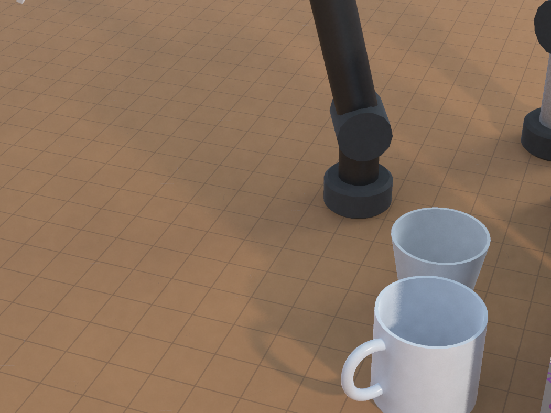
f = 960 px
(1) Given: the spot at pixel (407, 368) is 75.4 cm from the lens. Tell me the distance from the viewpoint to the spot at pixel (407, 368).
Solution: 75.4 cm
